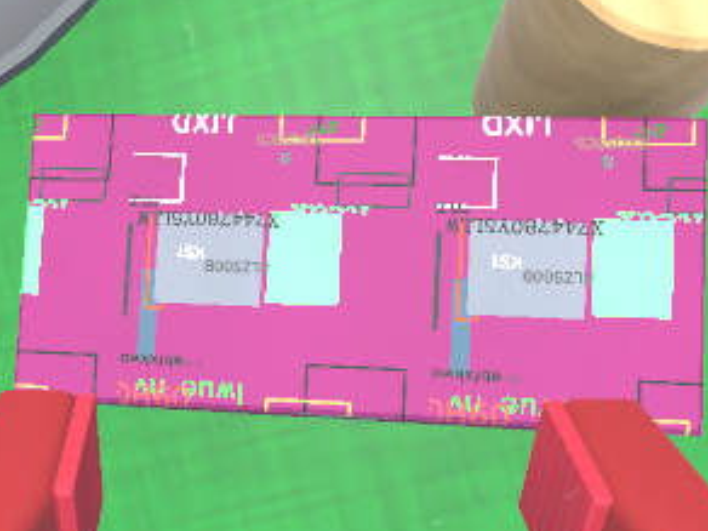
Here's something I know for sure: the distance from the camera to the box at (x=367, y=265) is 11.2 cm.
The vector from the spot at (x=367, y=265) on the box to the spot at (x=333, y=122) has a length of 1.9 cm.
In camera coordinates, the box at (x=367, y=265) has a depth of 11.2 cm.
